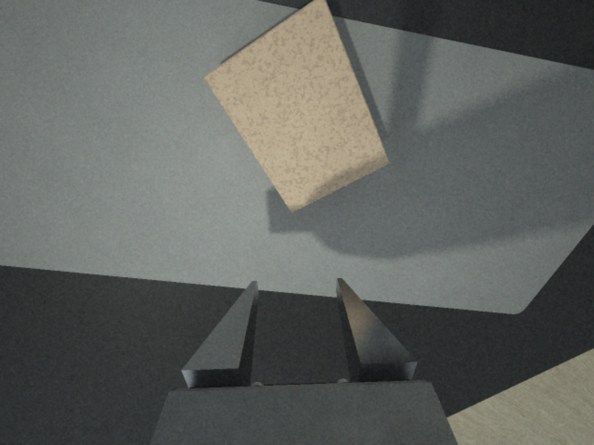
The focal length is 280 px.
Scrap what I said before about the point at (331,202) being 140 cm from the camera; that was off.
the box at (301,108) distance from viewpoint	17.2 cm
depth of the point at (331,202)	24.5 cm
